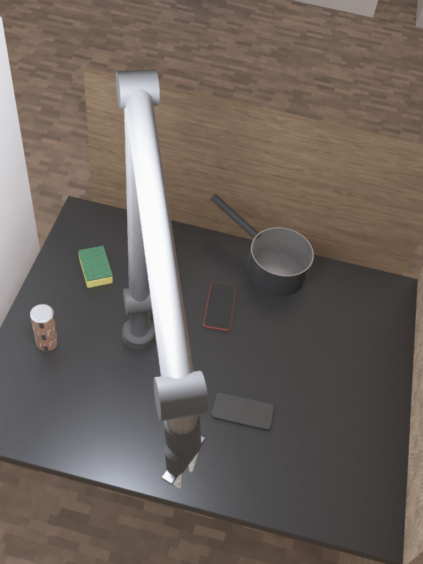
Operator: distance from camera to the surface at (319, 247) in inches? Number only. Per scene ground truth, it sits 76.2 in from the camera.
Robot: 76.2
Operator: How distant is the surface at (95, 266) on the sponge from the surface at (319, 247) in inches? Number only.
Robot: 27.2
